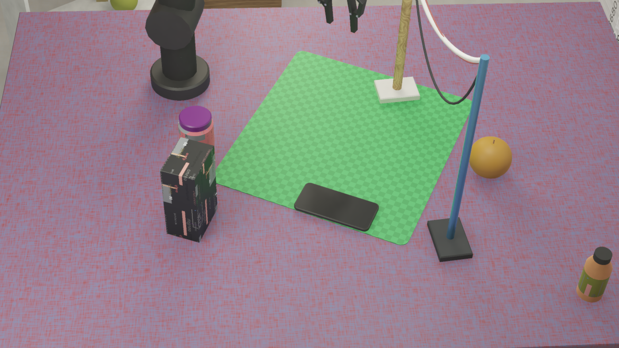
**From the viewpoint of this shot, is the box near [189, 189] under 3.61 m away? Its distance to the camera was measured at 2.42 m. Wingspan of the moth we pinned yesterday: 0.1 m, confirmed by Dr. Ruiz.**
Yes

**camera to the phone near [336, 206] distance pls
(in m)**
2.63 m

